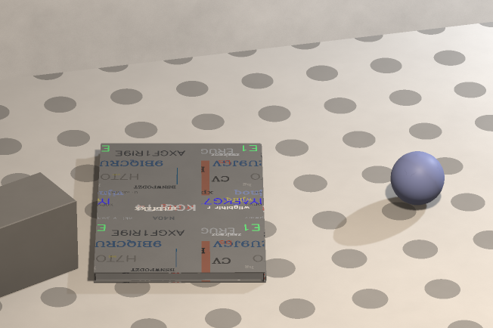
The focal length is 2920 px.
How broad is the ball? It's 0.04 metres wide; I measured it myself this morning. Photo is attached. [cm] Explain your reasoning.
Actual span ≈ 4.0 cm (given)
Answer: 4.0 cm
